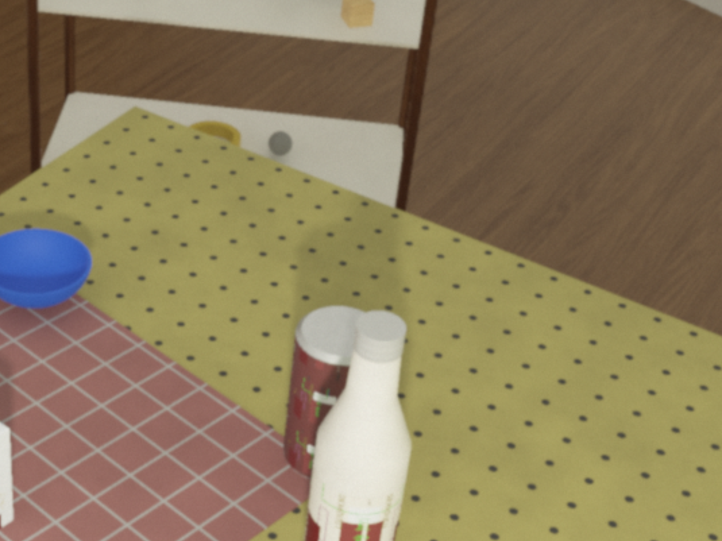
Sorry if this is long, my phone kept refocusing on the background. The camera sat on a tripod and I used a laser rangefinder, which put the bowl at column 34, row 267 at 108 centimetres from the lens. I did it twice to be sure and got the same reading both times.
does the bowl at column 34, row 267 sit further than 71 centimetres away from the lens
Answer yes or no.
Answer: yes
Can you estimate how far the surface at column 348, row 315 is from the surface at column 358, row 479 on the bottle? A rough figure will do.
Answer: Going straight from the surface at column 358, row 479 on the bottle to the surface at column 348, row 315 covers 15 centimetres.
